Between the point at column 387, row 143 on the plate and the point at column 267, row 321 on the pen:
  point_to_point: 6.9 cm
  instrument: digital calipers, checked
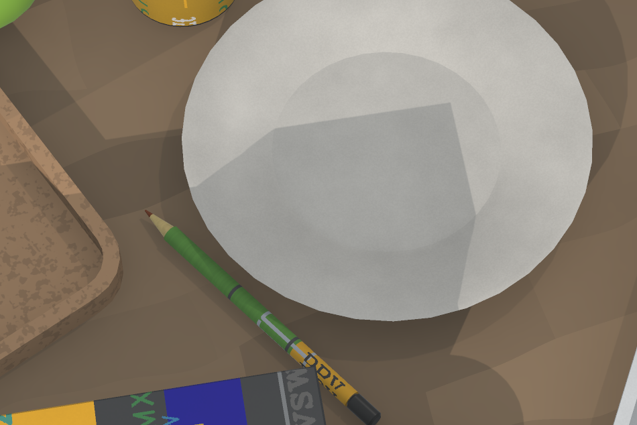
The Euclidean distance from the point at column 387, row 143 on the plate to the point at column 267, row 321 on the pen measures 6.9 cm.
